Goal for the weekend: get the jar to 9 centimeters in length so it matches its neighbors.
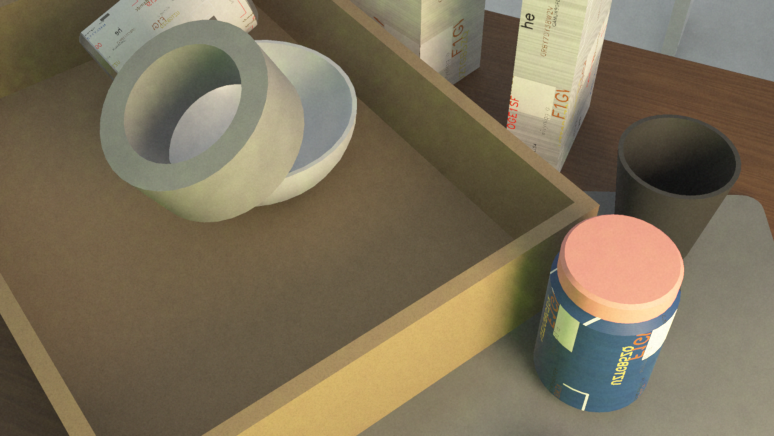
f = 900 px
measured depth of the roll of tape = 55 centimeters
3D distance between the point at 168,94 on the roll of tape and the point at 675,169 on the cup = 32 centimeters
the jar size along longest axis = 11 centimeters
